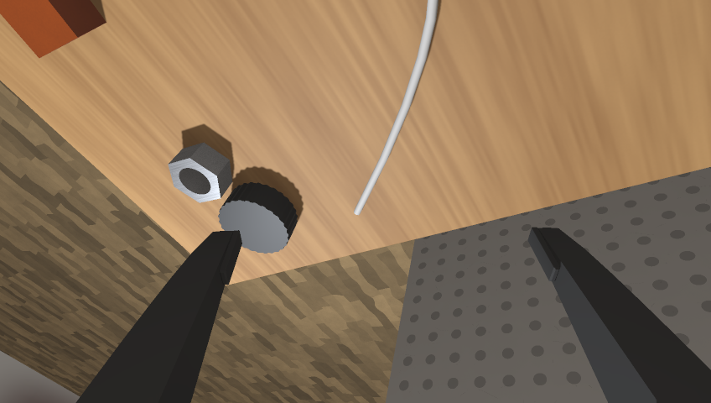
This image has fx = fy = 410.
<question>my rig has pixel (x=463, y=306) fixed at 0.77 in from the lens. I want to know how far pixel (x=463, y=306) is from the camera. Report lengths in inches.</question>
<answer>About 23 in, going by the photo. Is 0.77 in a typo?</answer>
